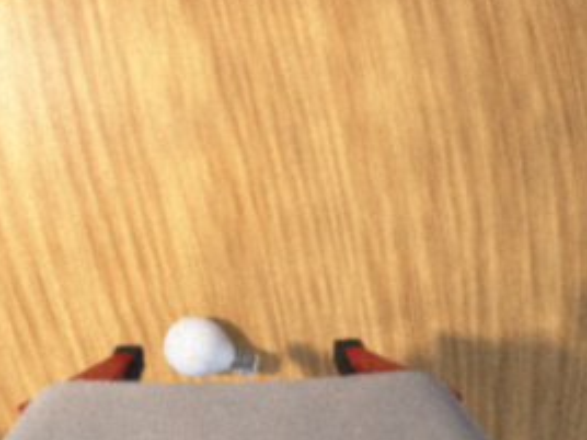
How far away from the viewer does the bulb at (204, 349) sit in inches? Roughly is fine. 9 inches
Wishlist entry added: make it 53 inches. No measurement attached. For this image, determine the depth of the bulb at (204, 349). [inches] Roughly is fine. 9 inches
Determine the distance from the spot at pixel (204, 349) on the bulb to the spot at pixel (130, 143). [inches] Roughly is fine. 4 inches
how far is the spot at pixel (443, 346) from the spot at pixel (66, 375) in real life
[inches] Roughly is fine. 9 inches
